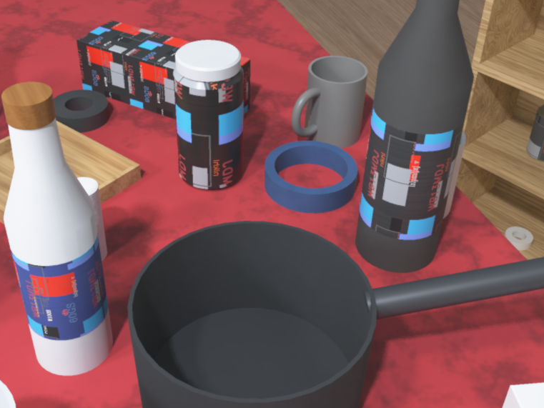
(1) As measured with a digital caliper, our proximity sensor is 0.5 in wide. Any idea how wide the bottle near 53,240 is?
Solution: 2.3 in
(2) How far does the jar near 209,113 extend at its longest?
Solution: 5.9 in
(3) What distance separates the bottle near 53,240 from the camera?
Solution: 19.1 in
